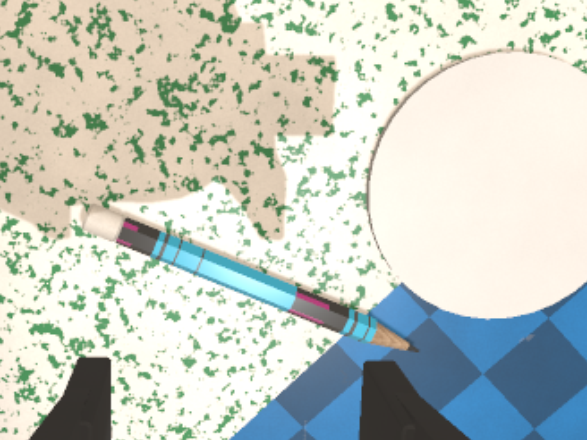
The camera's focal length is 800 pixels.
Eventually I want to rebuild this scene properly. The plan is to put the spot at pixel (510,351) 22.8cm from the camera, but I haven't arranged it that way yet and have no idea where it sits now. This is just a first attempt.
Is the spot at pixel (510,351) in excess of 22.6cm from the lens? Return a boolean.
True
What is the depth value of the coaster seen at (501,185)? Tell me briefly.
About 26.6cm from the camera.
